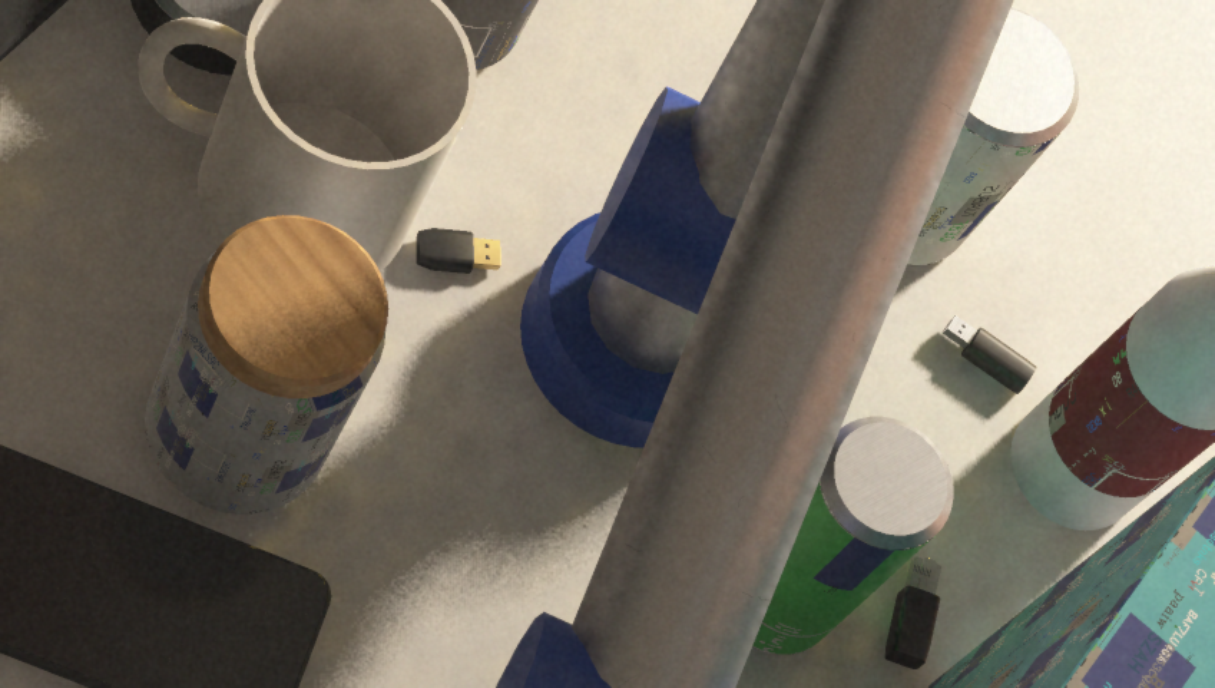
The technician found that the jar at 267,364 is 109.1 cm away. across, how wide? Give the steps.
Distance from the camera = 109.1 cm (as stated)
Opposite edges: (178, 321), (352, 408)
Apparent span = √((352 - 178)² + (408 - 321)²) = 195 px
Focal length ≈ 2990 px
Actual span = distance from the camera · apparent span / focal length = 109.1 · 195 / 2990 = 7.1 cm
